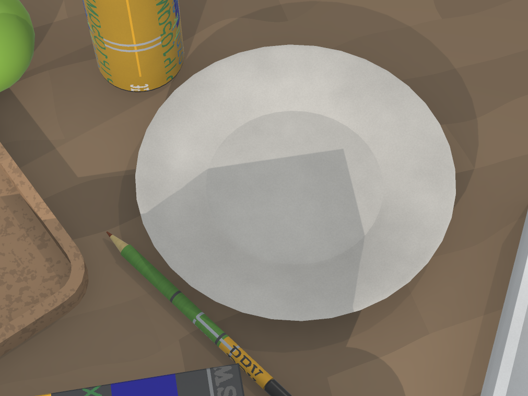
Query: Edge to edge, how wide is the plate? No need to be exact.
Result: 18 cm.
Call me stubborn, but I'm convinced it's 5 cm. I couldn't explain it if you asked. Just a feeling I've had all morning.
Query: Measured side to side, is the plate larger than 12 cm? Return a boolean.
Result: True
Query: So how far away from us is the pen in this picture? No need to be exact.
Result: 53 cm.
